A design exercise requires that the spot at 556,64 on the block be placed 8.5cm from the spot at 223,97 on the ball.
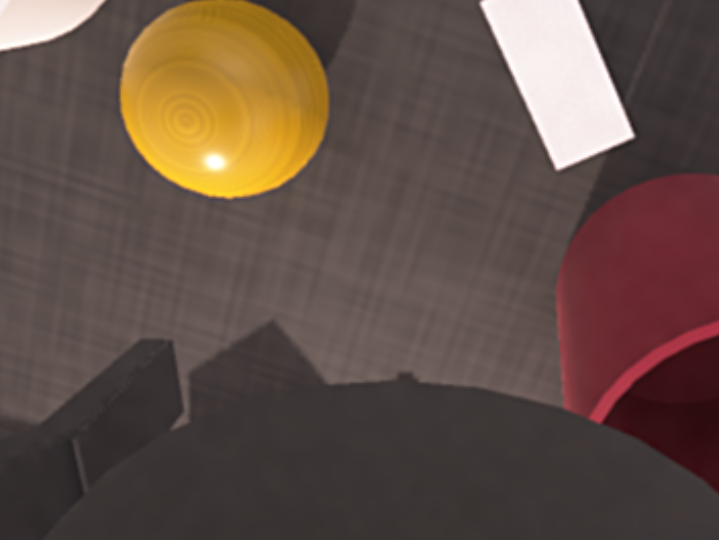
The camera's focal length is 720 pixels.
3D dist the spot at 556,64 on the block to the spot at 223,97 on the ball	8.8cm
